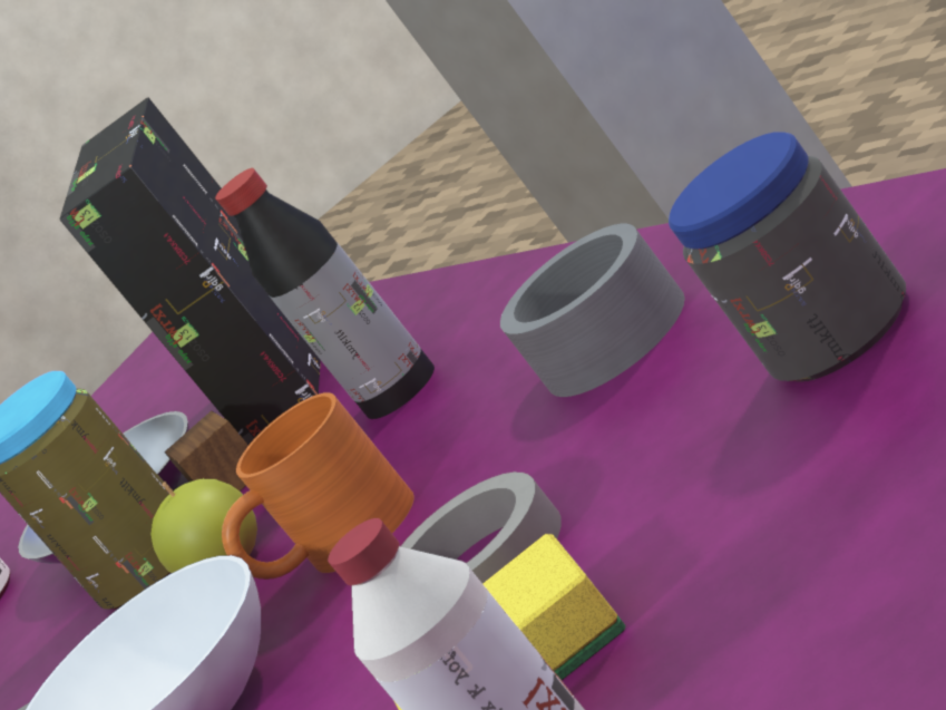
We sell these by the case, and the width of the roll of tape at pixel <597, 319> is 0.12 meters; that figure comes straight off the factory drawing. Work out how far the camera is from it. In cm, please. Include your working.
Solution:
Real size = 12.0 cm (as stated)
Edges: (526, 360), (659, 260)
Size in the image = √((659 − 526)² + (360 − 260)²) = 166 px
Focal length ≈ 2980 px
Depth = focal length × real size ÷ size in the image = 2980 × 12.0 ÷ 166 = 215.4 cm
